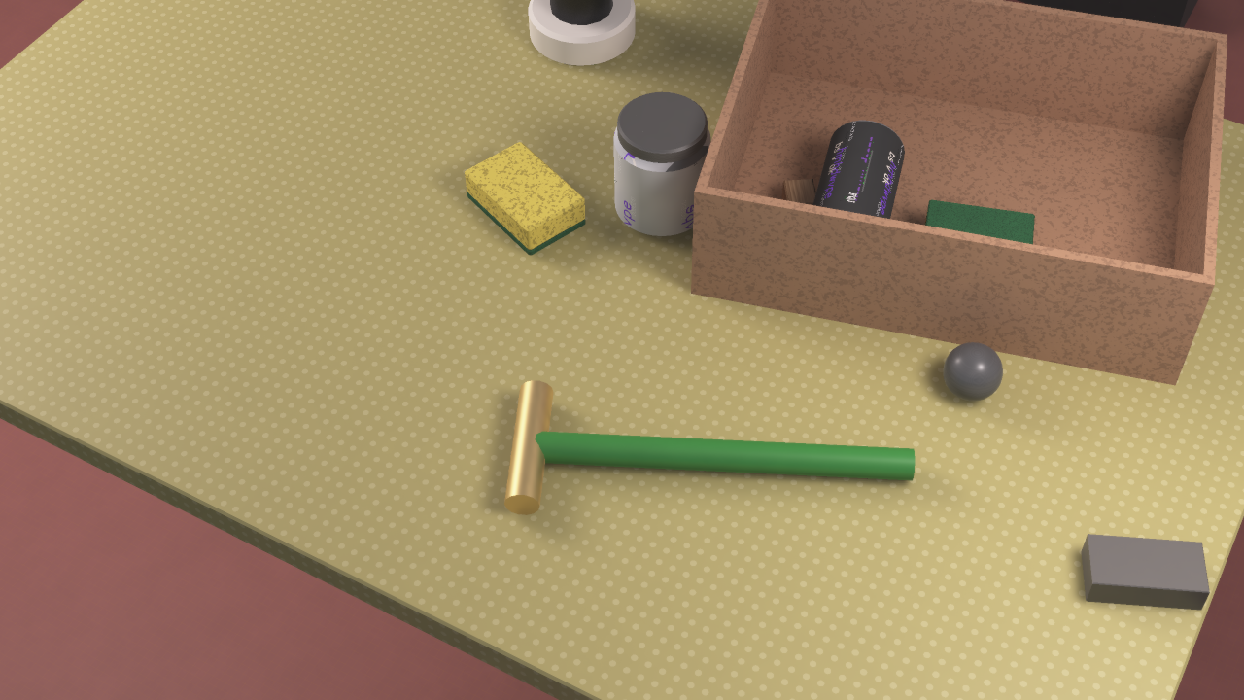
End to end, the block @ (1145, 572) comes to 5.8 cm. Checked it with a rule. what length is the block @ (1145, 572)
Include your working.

Real span ≈ 5.8 cm (as stated)
So the length is 5.8 cm.
